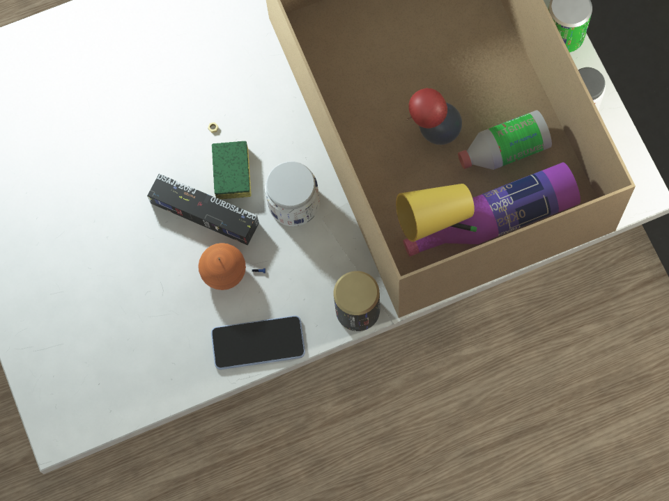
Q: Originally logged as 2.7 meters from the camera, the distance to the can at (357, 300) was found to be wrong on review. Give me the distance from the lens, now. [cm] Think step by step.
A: True span ≈ 7.1 cm
Endpoints: (334, 300), (379, 300)
Apparent span = 379 - 334 = 45 px
Focal length ≈ 1480 px
Distance from the camera = focal length × true span / apparent span = 1480 × 7.1 / 45 = 233.5 cm
